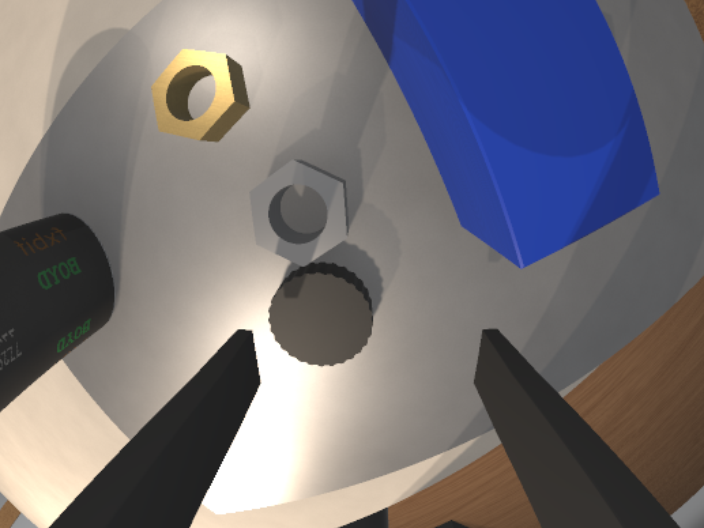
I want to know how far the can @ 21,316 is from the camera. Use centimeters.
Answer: Estimated at 7.6 cm.
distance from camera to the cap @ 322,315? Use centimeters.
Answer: 12.4 cm.
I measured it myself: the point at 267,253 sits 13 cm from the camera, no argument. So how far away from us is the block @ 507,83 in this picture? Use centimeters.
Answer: That's 6 cm.
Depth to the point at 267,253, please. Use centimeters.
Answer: That's given as 13 cm.
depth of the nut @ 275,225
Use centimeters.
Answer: The depth is 11.4 cm.
